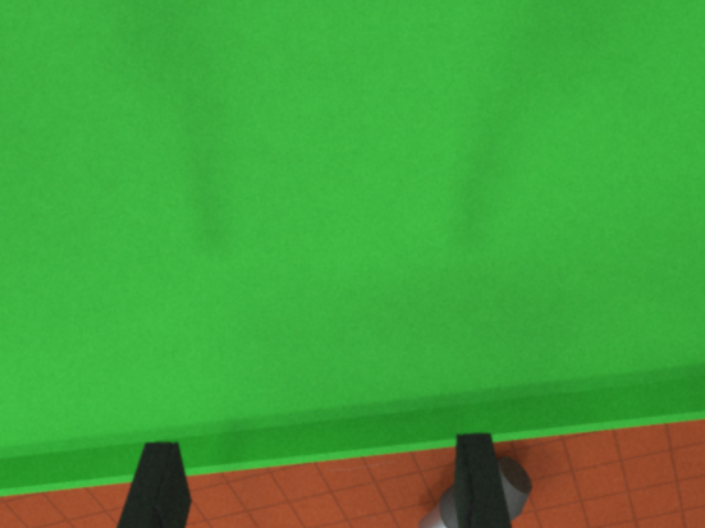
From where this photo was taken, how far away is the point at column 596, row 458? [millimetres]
around 202 mm
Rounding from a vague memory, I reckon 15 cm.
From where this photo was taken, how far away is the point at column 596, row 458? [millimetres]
around 202 mm
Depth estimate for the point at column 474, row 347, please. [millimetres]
around 177 mm
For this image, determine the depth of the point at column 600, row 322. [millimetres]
around 172 mm
